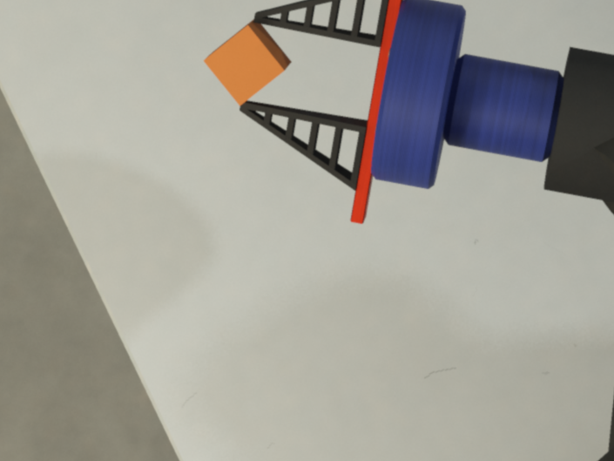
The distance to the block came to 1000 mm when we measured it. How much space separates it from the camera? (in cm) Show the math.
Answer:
Distance from the camera ≈ 100.0 cm, as given
Answer: 100.0 cm
